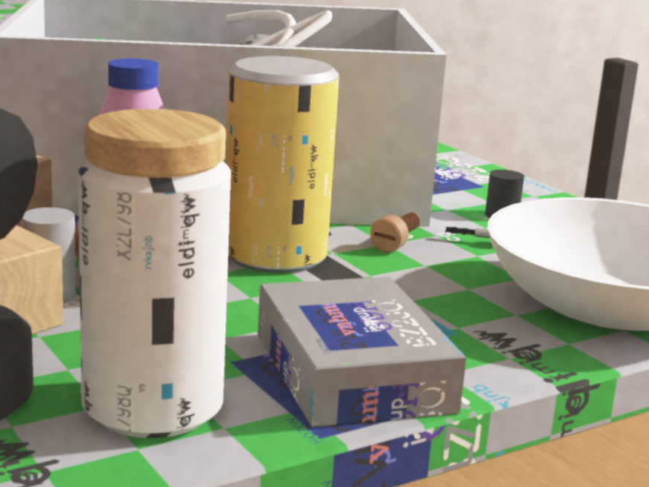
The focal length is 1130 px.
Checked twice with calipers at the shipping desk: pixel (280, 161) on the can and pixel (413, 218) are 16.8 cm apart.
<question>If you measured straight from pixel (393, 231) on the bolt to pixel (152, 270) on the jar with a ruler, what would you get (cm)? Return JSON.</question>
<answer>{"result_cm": 37}</answer>
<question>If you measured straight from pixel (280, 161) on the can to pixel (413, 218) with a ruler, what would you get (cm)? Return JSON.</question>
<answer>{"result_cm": 16.8}</answer>
